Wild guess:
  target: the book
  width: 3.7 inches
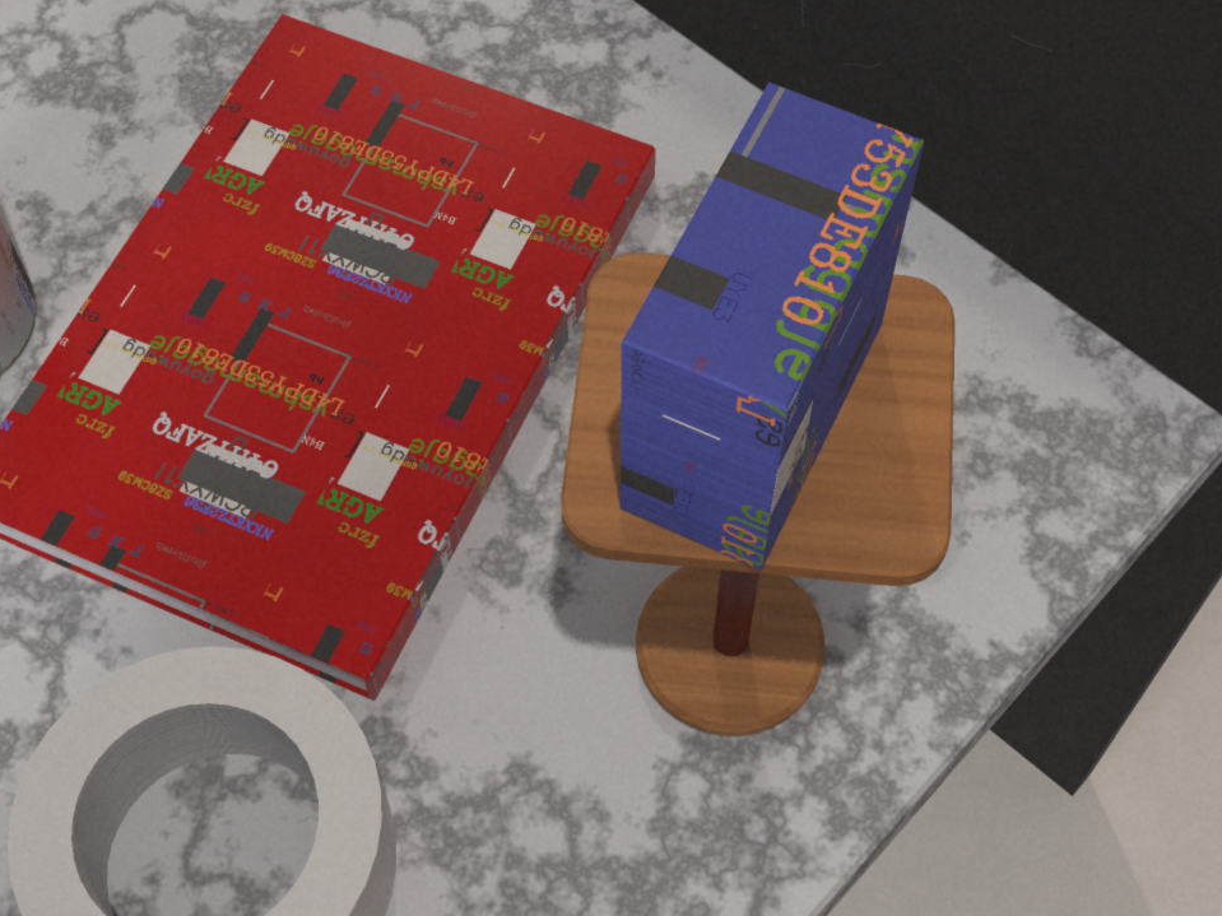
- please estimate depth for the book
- 28.1 inches.
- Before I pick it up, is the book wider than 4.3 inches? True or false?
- True.
